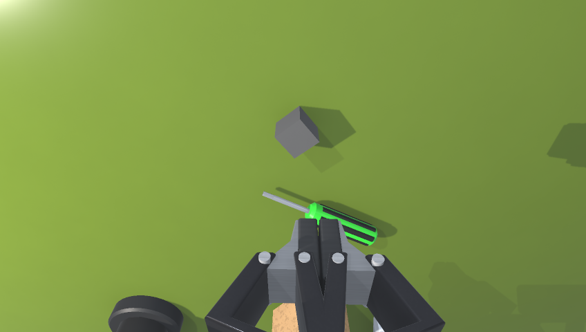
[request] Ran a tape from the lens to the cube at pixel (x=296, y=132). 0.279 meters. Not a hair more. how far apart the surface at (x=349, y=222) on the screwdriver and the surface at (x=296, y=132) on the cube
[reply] About 0.133 meters
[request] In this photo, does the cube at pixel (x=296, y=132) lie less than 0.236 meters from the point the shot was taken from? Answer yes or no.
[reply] No
